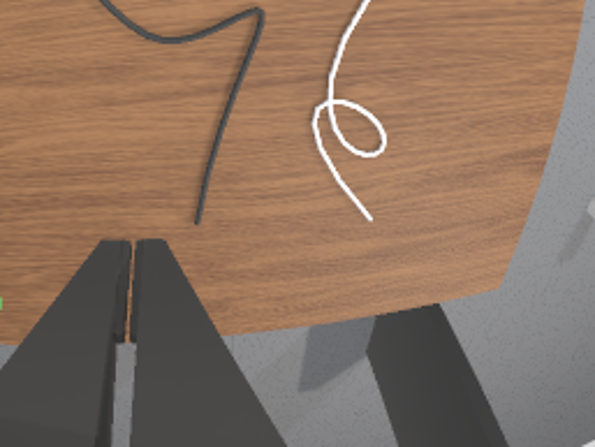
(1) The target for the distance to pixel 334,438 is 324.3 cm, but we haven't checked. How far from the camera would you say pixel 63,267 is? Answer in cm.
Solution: 36.8 cm from the camera.
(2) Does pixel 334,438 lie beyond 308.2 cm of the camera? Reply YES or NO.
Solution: NO
